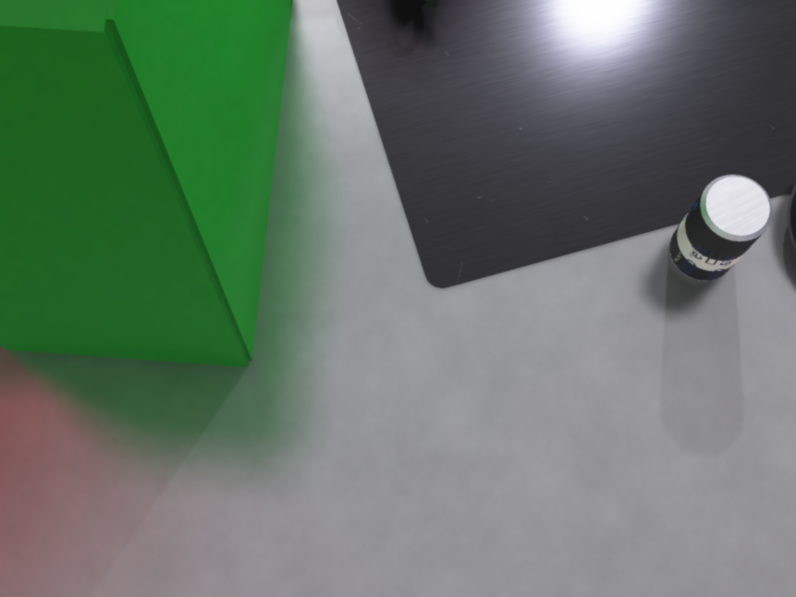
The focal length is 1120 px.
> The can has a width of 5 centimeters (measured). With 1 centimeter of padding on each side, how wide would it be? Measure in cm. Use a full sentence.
It works out to 7 centimeters.
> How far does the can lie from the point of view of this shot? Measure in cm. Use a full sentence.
Along the camera's viewing axis, the can is 80 centimeters out.
